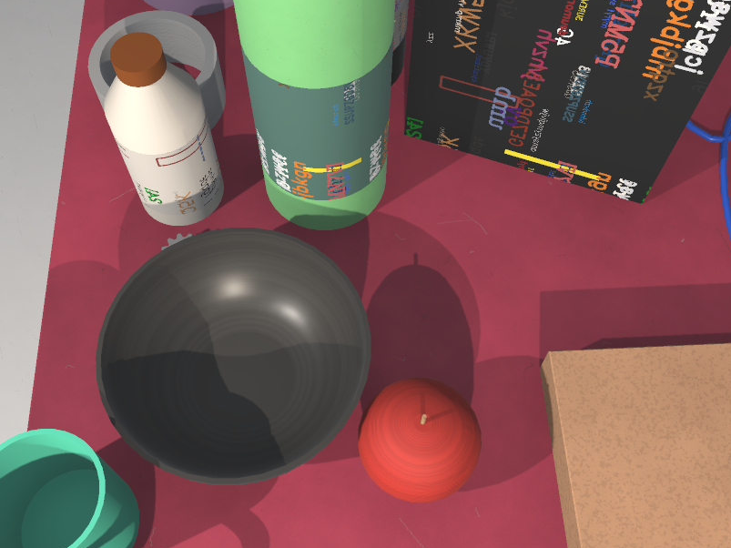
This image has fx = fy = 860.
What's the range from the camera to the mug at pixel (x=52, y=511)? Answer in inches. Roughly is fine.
Approx. 20 inches

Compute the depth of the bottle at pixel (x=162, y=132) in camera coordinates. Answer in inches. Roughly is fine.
Approx. 20 inches

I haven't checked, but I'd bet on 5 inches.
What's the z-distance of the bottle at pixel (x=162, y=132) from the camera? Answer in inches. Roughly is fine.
Approx. 20 inches

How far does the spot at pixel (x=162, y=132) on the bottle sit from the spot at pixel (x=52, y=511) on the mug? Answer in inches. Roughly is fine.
Approx. 9 inches

